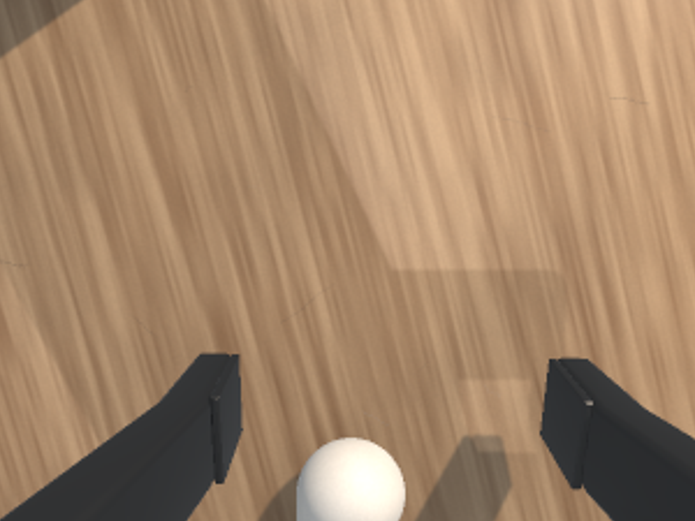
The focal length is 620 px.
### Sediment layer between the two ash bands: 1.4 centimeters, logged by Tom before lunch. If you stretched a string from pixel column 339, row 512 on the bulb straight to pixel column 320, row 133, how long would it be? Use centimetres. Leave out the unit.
9.2

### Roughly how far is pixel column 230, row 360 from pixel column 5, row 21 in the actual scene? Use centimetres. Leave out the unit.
10.2

